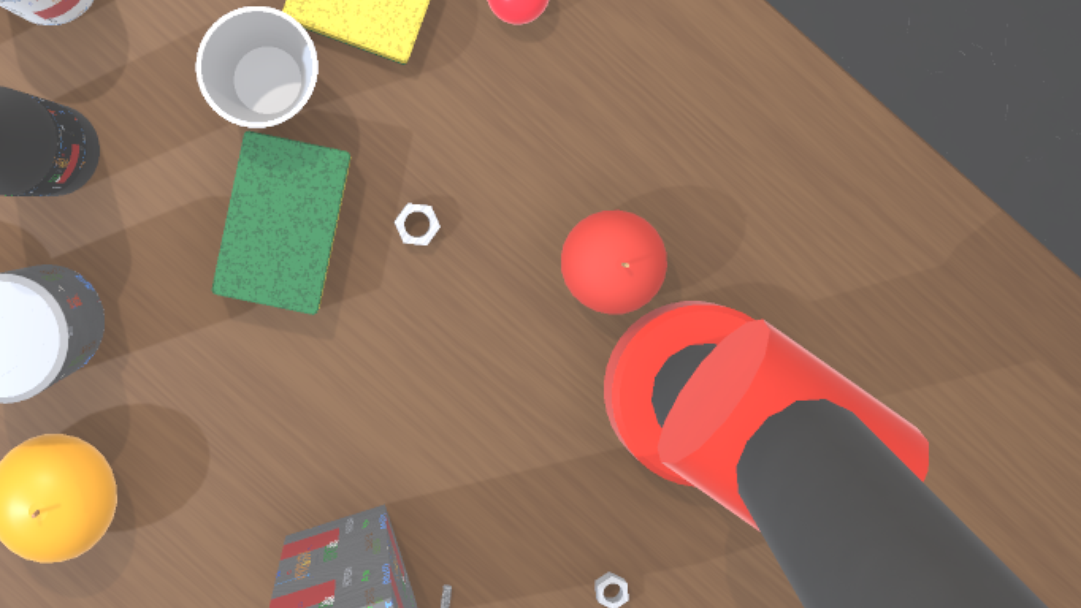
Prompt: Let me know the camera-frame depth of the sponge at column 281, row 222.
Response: 78.9 cm

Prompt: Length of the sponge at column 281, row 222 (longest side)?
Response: 10.3 cm

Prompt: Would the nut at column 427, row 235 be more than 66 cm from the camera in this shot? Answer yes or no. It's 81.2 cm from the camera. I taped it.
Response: yes

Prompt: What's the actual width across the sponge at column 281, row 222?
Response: 6.7 cm

